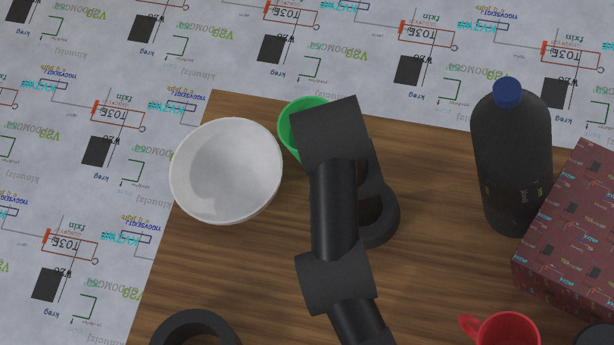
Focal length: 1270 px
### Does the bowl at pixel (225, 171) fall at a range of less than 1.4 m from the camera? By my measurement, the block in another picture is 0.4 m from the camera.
no

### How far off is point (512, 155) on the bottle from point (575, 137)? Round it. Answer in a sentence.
The Euclidean distance from point (512, 155) on the bottle to point (575, 137) measures 1 m.

